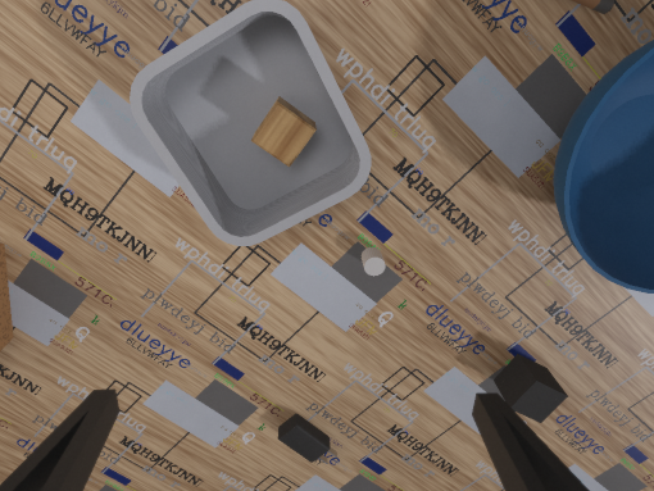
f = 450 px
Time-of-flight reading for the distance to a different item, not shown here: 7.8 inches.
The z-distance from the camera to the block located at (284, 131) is 11.2 inches.
